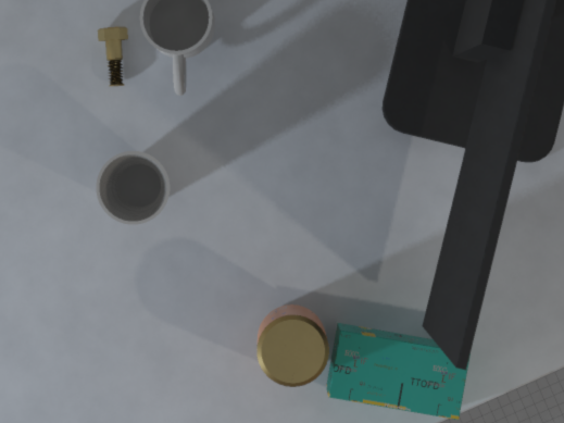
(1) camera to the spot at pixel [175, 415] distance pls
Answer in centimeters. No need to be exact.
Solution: approx. 200 cm
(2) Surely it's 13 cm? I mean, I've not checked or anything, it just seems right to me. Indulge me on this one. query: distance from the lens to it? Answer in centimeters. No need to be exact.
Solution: approx. 200 cm
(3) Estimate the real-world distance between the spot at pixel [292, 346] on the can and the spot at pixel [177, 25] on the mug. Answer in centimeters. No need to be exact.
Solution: approx. 34 cm
